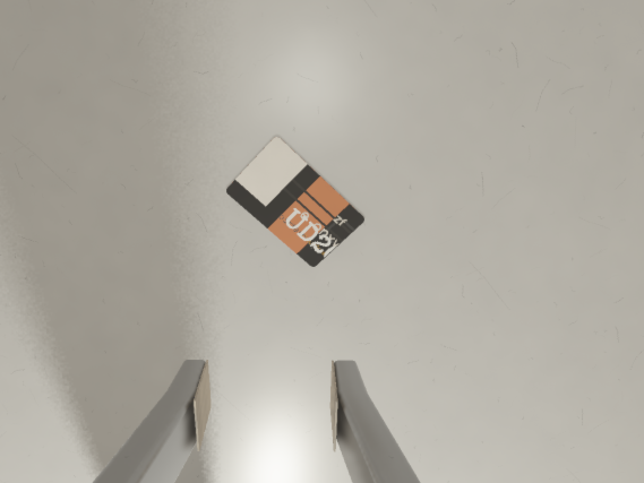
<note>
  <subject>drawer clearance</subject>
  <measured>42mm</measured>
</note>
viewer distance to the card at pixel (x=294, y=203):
340mm
